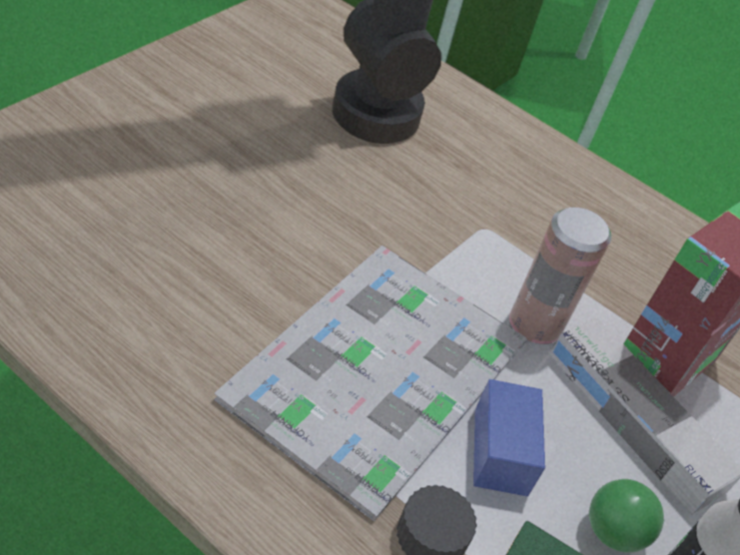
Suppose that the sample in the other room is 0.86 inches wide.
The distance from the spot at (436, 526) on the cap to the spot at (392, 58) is 19.4 inches.
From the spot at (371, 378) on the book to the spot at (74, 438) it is 32.3 inches.
